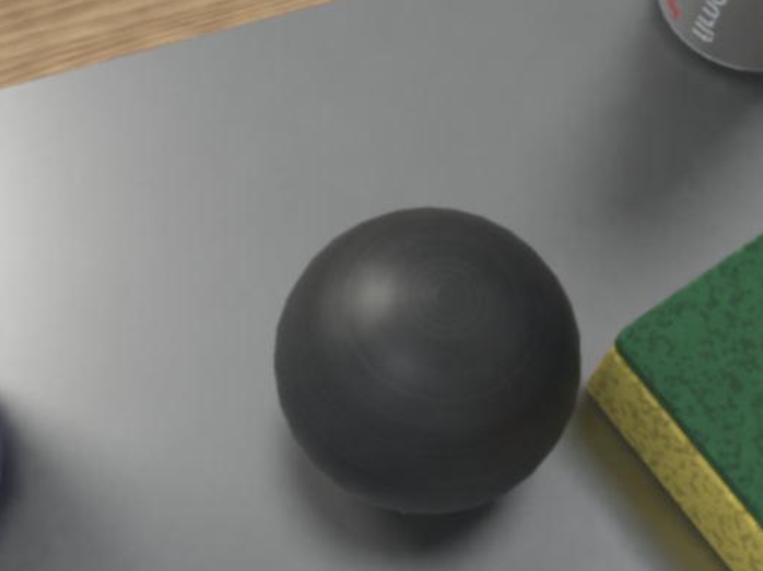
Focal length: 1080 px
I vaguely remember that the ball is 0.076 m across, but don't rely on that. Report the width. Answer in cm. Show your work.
Distance ≈ 22.2 cm
Edges: (274, 359), (579, 359)
Apparent size = 579 - 274 = 305 px
Actual size = distance * apparent size / focal length = 22.2 * 305 / 1080 = 6.3 cm
